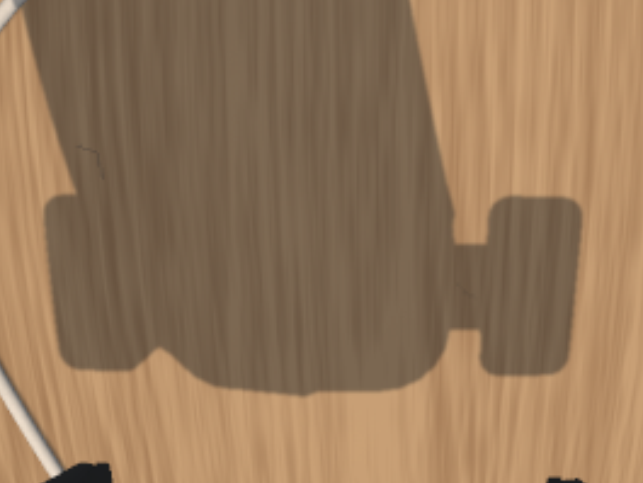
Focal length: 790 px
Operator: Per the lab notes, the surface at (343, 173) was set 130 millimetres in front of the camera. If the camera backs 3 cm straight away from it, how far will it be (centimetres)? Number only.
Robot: 16
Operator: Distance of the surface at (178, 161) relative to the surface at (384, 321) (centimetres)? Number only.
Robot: 4.5
